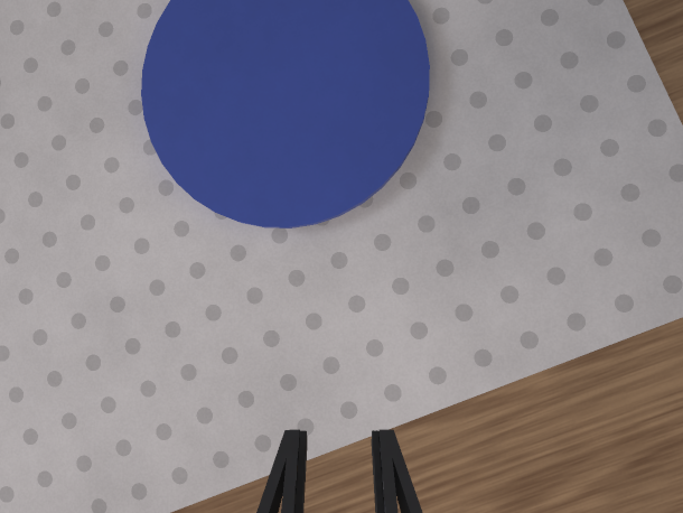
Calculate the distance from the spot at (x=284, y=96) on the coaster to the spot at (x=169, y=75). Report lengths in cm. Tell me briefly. Estimated: 3.9 cm.
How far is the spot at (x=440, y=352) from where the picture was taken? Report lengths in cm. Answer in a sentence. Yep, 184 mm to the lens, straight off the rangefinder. You said it's 18.4 cm.
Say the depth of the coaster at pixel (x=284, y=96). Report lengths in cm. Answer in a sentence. The depth is 19 cm.
